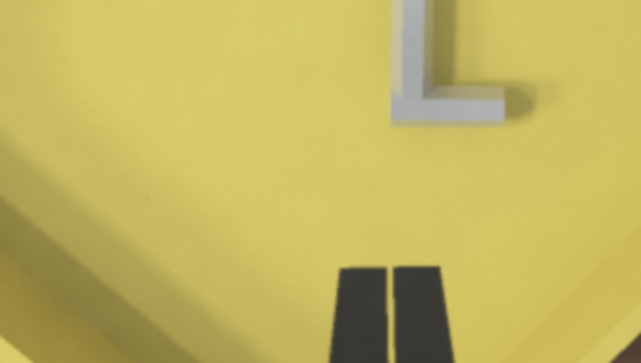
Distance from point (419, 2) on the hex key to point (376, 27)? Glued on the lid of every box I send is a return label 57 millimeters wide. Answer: 13 millimeters
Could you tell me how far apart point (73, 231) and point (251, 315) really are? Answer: 43 millimeters
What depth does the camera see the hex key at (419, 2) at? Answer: 198 millimeters
